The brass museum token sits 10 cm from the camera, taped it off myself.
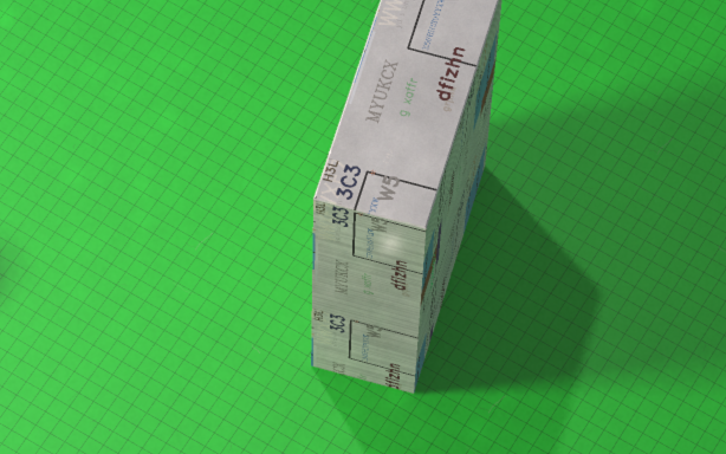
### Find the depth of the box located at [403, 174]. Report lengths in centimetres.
It's about 190 cm away.

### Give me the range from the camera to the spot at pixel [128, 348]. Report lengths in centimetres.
Around 208 cm.

